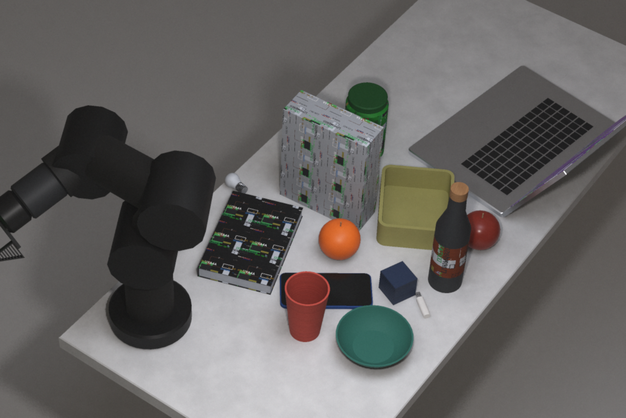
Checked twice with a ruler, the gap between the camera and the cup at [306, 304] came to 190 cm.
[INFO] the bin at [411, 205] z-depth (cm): 213
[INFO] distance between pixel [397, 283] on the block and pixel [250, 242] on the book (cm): 21
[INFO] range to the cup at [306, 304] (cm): 190
